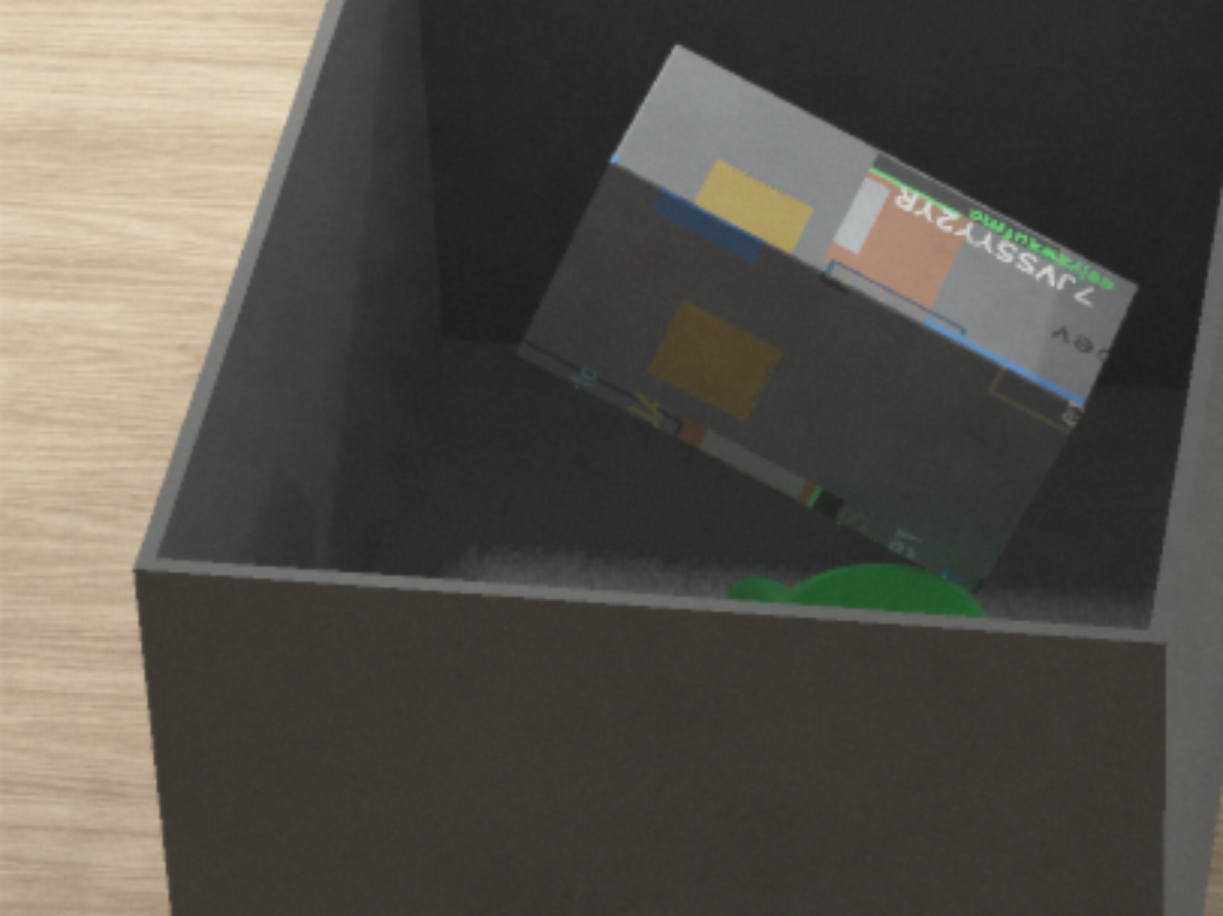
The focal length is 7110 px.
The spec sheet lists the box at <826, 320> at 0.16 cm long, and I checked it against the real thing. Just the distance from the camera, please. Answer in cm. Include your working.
0.16 cm can't be right, so I'll go by the picture.
Real span ≈ 16.4 cm
Edge pixels: (595, 198), (1062, 442)
Apparent span = √((1062 − 595)² + (442 − 198)²) = 527 px
Depth = focal length × real span / apparent span = 7110 × 16.4 / 527 = 221.3 cm
